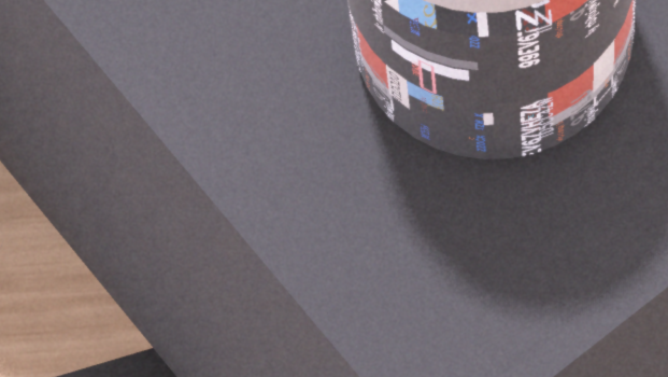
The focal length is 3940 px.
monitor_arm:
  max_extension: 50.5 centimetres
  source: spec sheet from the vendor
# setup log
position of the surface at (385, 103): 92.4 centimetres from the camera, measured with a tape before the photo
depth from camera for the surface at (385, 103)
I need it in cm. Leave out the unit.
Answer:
92.4
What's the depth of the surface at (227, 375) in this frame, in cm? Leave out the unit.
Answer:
110.9
